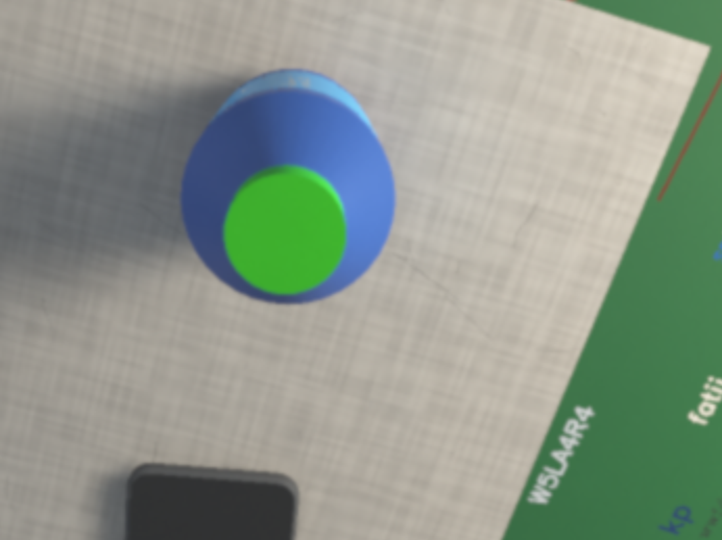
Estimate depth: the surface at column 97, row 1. around 351 millimetres
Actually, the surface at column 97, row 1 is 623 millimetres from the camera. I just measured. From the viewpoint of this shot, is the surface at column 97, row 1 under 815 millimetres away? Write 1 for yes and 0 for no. 1
